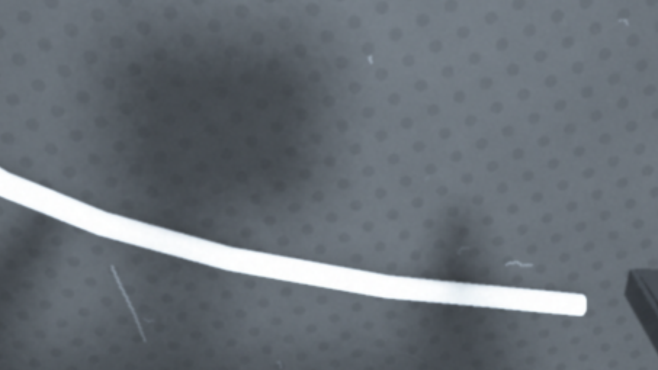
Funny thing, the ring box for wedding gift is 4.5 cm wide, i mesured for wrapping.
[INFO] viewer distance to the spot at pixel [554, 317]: 25.5 cm.
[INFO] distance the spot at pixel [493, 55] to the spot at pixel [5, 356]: 18.3 cm.
